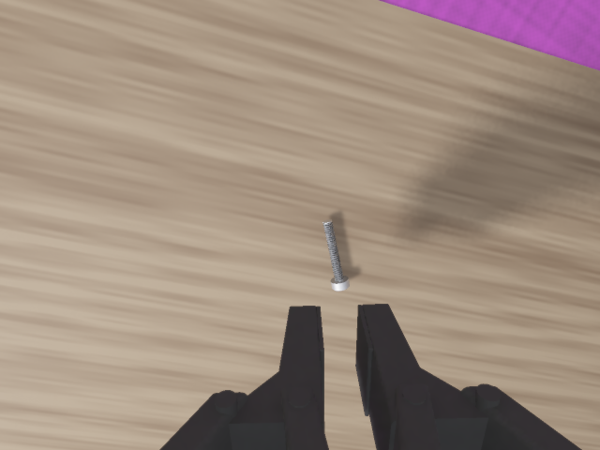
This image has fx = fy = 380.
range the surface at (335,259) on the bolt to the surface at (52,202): 11 centimetres
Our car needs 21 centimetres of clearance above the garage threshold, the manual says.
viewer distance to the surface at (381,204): 16 centimetres
